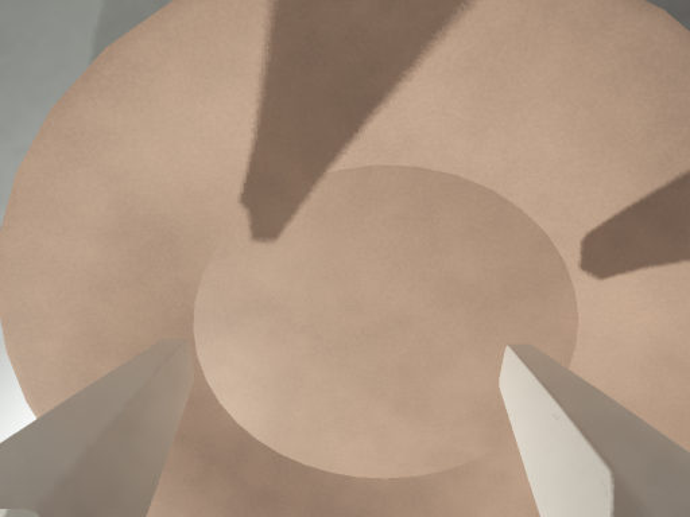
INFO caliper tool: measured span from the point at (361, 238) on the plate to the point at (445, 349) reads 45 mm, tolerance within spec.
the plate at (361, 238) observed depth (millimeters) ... 120
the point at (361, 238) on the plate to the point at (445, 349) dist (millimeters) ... 45
